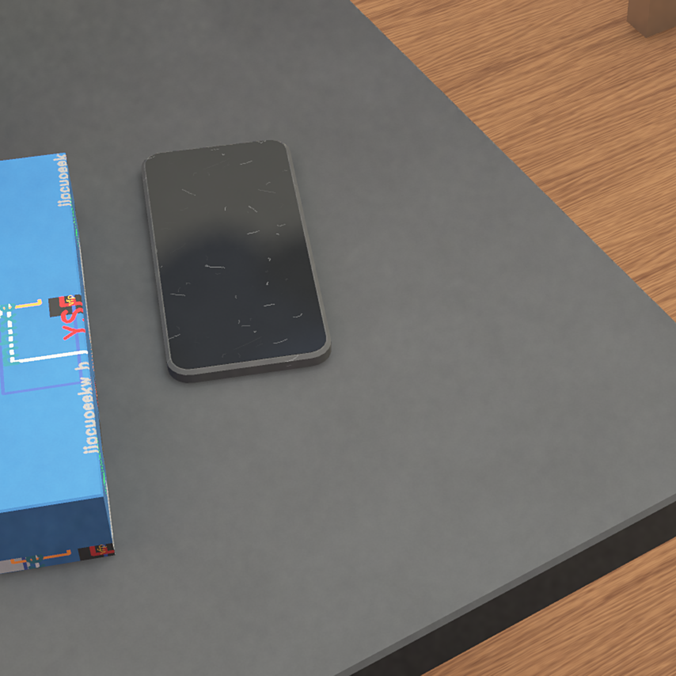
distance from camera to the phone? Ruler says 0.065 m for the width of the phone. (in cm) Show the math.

Physical size: about 6.5 cm (given)
Endpoints: (154, 270), (311, 249)
Apparent size = sqrt((311 - 154)^2 + (270 - 249)^2) = 158 px
Focal length: about 1870 px
Distance from the camera = focal length * physical size / apparent size = 1870 * 6.5 / 158 = 76.9 cm
